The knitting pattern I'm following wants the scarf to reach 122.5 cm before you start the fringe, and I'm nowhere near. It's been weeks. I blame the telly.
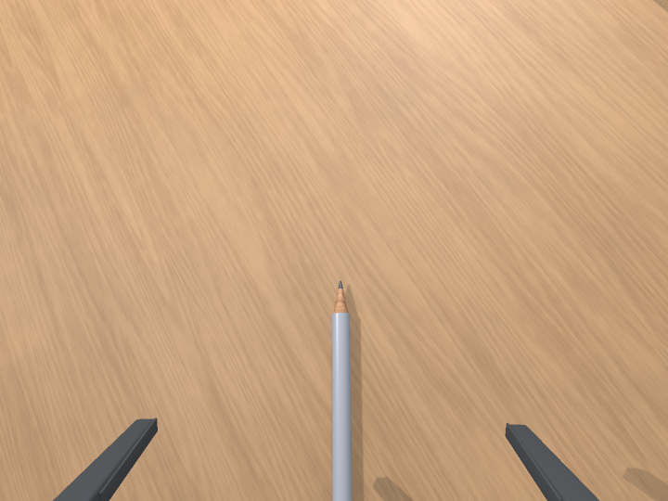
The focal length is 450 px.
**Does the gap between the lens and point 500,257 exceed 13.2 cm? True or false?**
true

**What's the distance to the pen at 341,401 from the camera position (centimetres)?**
19.6 cm

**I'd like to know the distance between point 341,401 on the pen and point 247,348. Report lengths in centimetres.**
5.4 cm

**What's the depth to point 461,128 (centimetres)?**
22.7 cm

